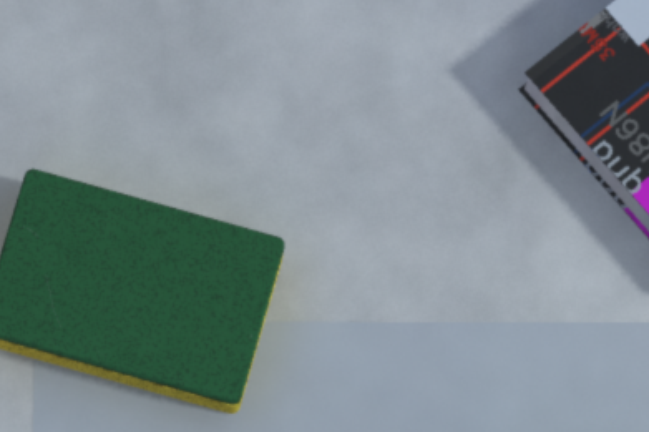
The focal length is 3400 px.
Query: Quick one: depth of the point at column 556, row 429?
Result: 1.39 metres.
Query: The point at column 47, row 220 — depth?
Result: 1.38 metres.
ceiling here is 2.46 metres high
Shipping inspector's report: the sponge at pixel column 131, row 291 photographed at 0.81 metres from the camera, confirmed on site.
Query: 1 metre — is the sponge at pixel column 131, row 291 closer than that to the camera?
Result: Yes.
